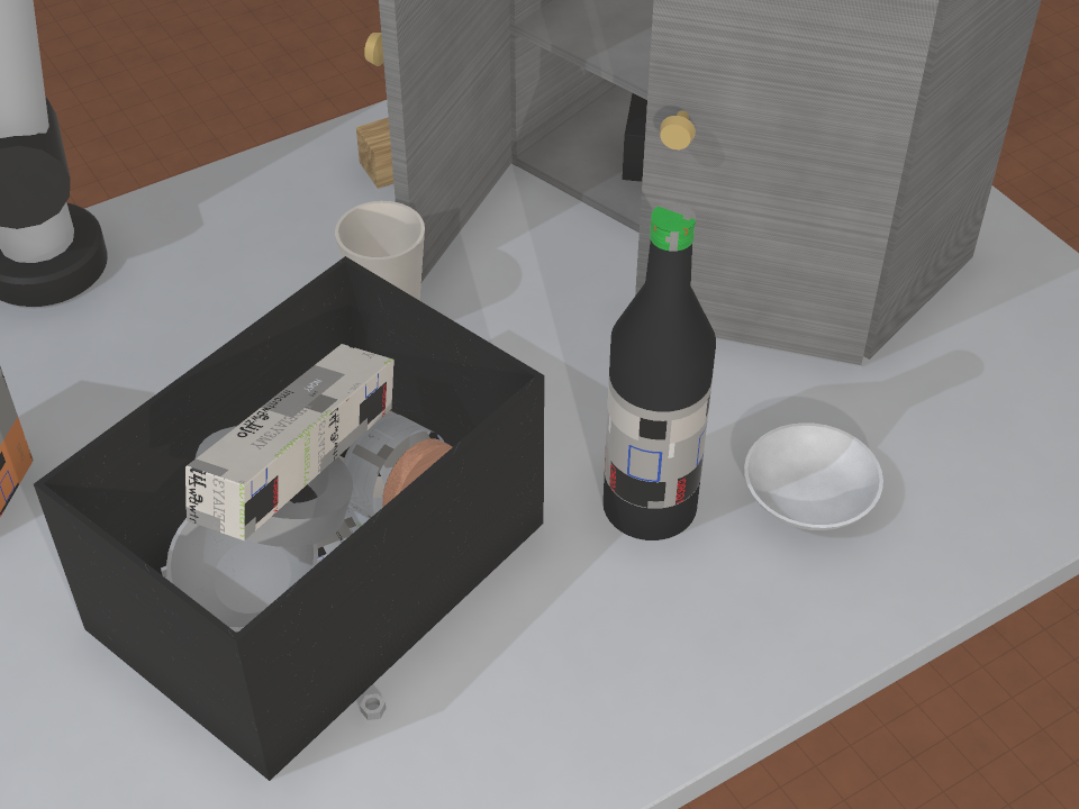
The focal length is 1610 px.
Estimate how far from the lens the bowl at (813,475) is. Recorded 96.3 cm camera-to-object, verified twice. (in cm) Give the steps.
Distance = 96.3 cm, as given
There's nothing to calculate: the depth is 96.3 cm.
